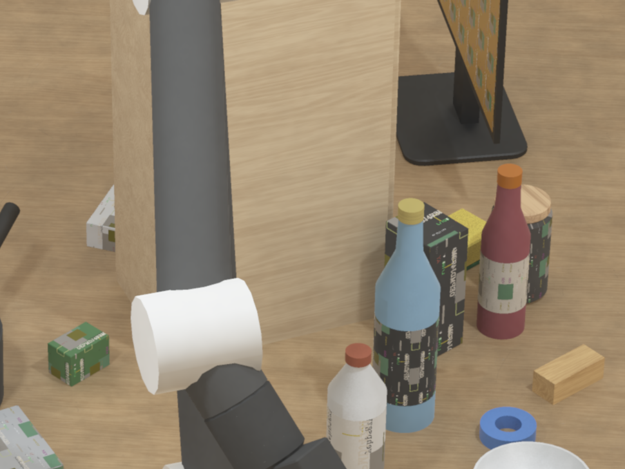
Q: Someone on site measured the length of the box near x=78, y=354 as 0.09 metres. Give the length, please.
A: 0.09 metres
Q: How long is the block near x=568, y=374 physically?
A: ~0.1 metres
